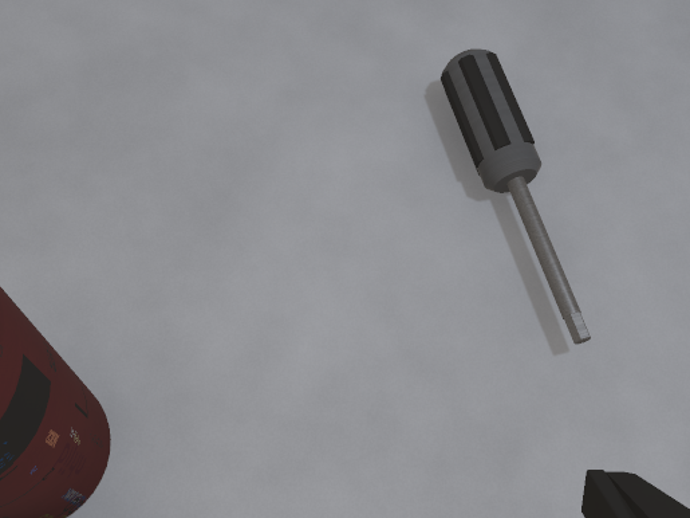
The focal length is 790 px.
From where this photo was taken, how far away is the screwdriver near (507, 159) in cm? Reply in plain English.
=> The depth of the screwdriver near (507, 159) is 30 cm.
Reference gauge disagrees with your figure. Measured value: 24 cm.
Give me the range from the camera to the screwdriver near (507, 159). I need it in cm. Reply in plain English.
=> The screwdriver near (507, 159) is at a depth of 24 cm.
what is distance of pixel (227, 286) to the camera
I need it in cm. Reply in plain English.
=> Measured from the camera, pixel (227, 286) is 24 cm away.
